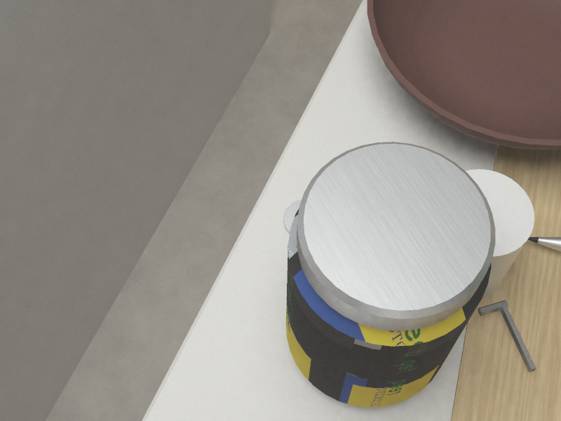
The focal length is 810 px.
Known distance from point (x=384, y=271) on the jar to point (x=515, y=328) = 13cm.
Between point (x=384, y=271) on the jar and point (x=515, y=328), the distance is 13cm.
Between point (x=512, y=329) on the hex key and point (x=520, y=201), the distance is 6cm.
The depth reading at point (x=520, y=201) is 35cm.
